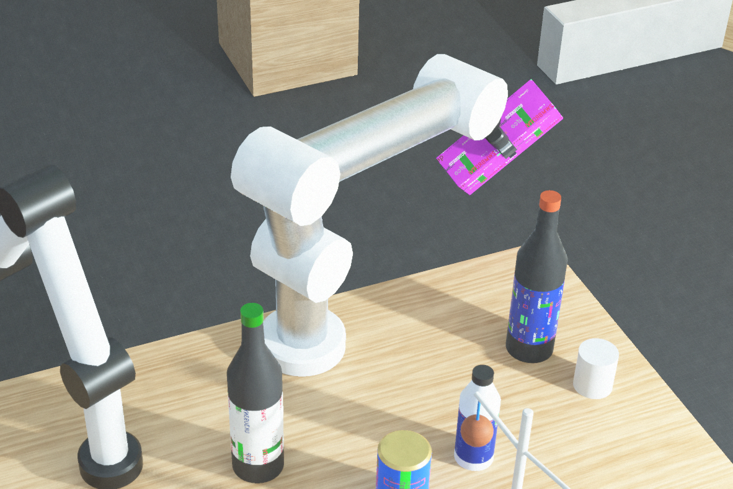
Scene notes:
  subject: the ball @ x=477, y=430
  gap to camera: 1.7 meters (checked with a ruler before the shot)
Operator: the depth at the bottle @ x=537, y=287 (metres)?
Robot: Depth: 2 meters.
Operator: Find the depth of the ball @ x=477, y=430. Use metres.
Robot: You said it's 1.7 meters.
